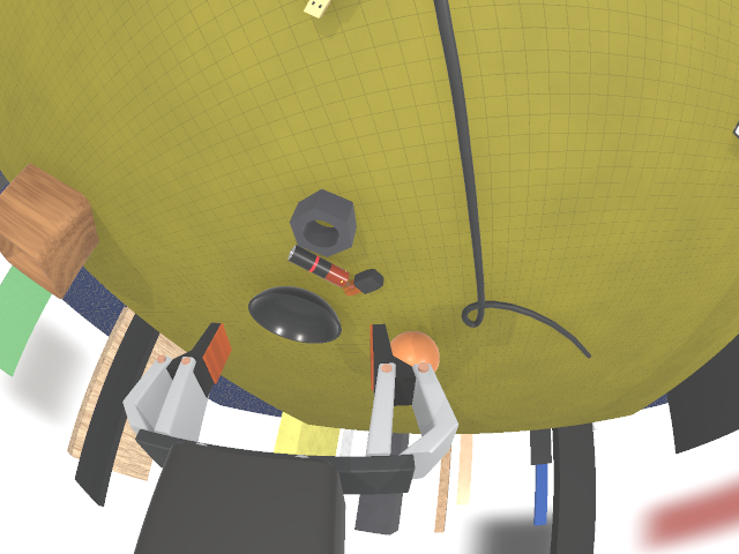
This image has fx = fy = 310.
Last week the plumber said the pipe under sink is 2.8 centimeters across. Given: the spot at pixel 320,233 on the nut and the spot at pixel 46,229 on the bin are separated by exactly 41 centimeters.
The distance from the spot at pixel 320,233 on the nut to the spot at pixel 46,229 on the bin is 41 centimeters.
